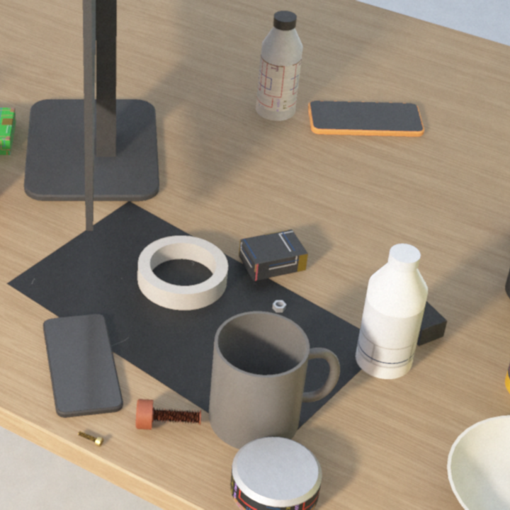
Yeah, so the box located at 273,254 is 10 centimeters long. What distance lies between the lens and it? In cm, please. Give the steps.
Real span: about 10.0 cm (your figure)
Edge pixels: (242, 261), (303, 248)
Span in pixels = sqrt((303 - 242)^2 + (261 - 248)^2) = 62 px
Focal length: about 1250 px
Distance = focal length * real span / span in pixels = 1250 * 10.0 / 62 = 201.6 cm
